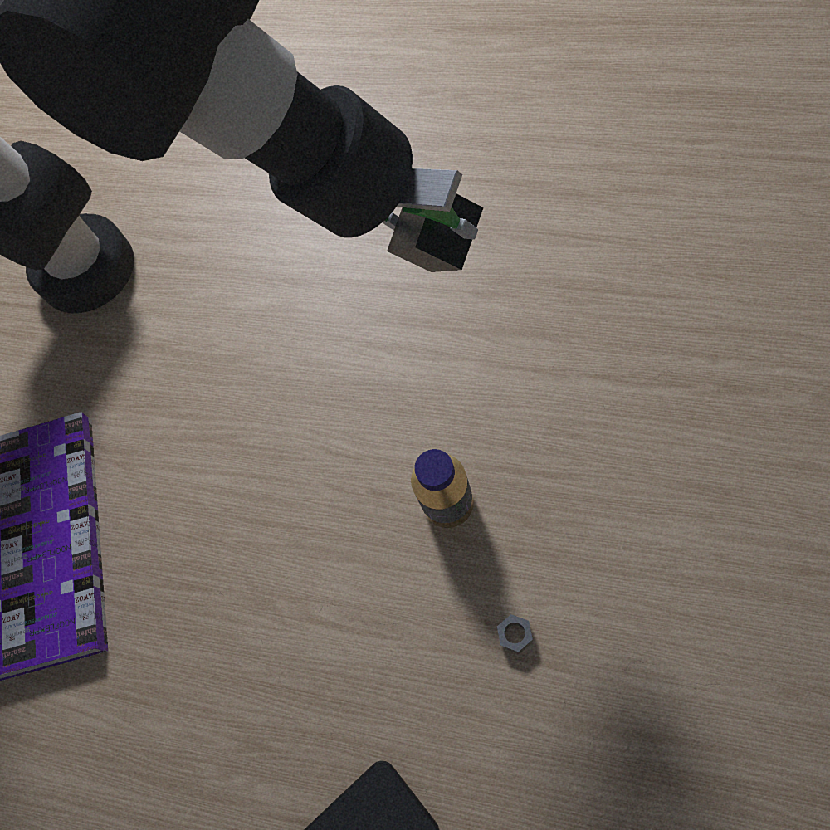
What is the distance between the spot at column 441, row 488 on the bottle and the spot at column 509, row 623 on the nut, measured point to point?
123 millimeters
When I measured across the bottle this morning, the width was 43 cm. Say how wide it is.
43 cm can't be right. It looks like about 43 millimeters.
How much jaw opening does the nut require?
26 millimeters
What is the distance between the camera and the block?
513 millimeters
